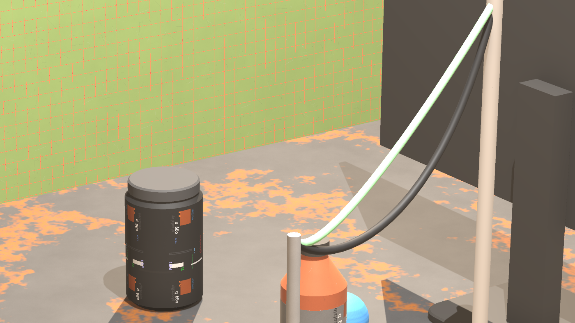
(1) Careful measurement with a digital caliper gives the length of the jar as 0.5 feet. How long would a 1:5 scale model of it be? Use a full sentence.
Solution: It works out to 0.1 feet.
